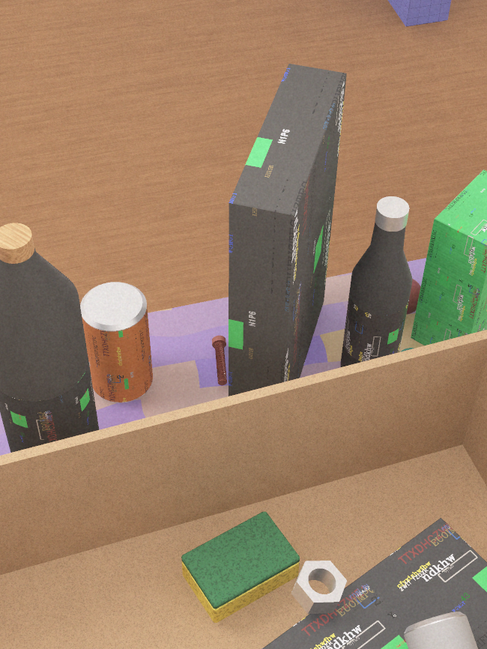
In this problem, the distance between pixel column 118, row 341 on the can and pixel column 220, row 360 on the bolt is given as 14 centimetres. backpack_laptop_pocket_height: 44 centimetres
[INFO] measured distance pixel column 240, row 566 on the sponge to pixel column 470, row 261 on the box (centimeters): 36
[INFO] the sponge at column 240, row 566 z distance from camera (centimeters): 93
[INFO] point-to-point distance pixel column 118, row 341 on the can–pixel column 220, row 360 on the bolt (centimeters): 14
